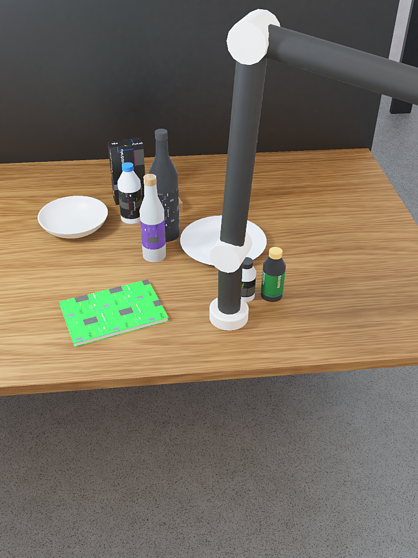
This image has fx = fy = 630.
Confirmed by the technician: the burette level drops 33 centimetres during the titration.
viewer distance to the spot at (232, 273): 132 centimetres
